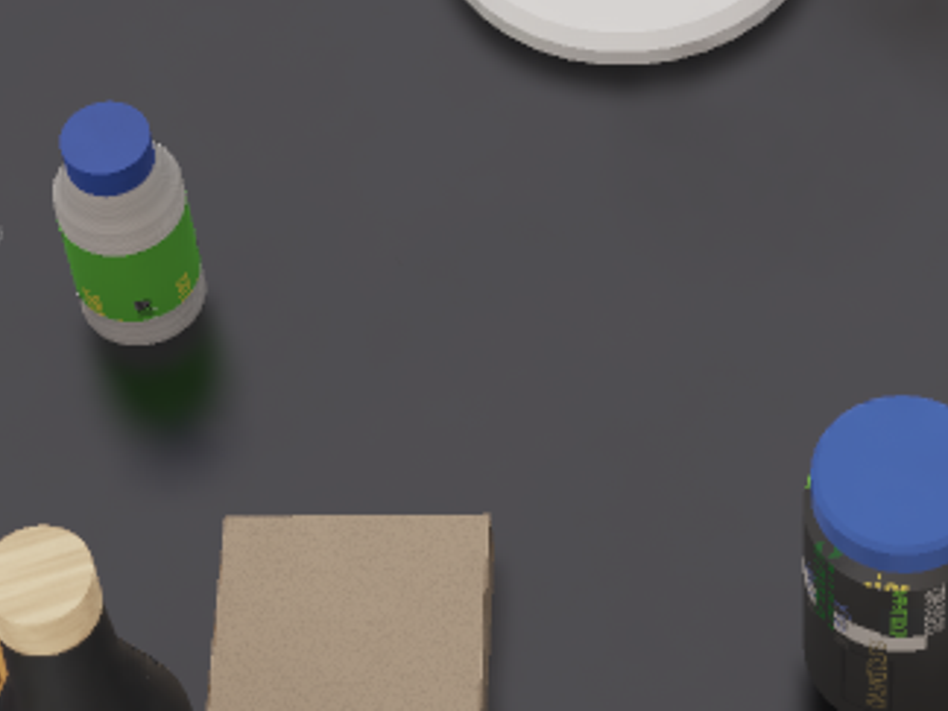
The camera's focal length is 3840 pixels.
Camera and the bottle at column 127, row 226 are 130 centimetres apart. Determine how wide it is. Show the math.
Distance ≈ 130.0 cm (as stated)
Endpoints: (62, 238), (187, 207)
Apparent size = √((187 − 62)² + (238 − 207)²) = 129 px
Physical size = distance × apparent size ÷ focal length = 130.0 × 129 ÷ 3840 = 4.4 cm
